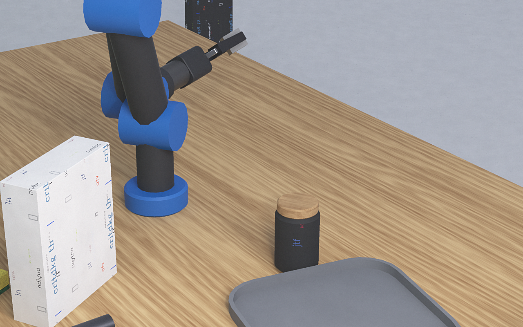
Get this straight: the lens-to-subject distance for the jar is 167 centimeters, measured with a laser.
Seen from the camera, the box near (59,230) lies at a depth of 154 centimeters.
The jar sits 167 centimeters from the camera.
